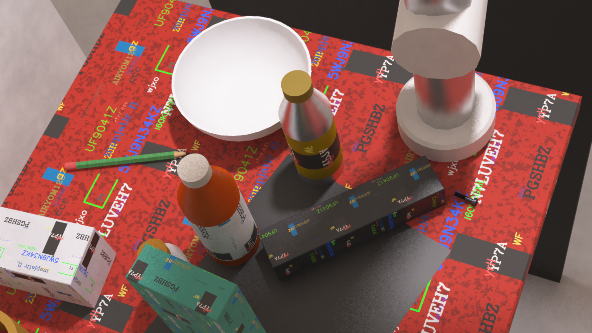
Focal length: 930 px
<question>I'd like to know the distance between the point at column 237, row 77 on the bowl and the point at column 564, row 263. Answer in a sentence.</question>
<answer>The distance is about 95.6 cm.</answer>
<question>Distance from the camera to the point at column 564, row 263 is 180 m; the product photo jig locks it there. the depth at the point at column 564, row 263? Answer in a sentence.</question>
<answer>I think there's been a mix-up: it looks like 179.9 cm, not 180 m.</answer>
